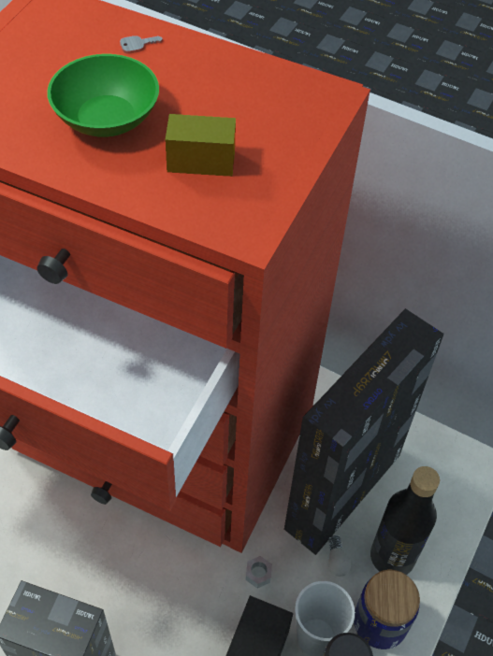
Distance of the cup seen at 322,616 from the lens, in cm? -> 116.2 centimetres
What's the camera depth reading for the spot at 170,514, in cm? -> 119.4 centimetres
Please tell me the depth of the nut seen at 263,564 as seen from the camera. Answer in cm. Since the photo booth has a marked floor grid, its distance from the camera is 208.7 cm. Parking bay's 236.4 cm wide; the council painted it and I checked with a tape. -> 208.7 centimetres
